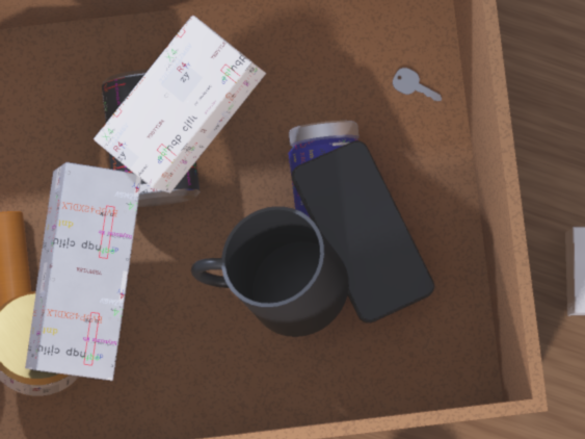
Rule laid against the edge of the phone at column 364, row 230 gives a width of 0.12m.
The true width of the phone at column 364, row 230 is 0.12m.
